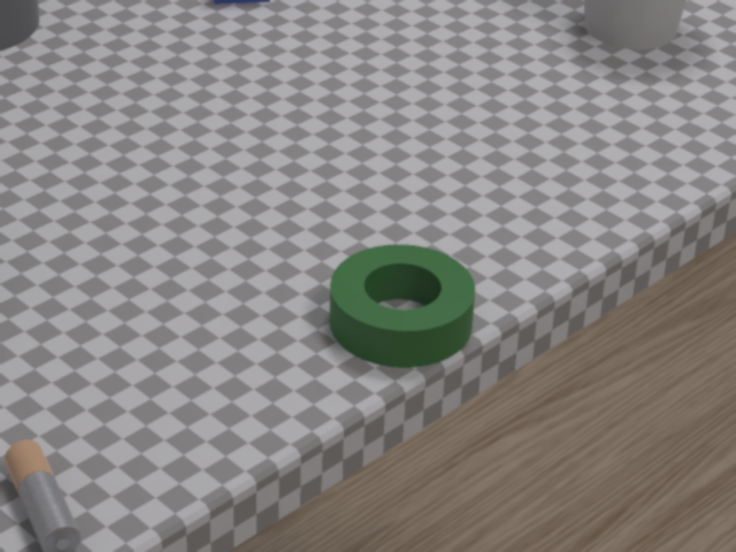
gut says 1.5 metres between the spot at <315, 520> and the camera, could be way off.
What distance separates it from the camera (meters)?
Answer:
Measured from the camera, the spot at <315, 520> is 1.878 metres away.
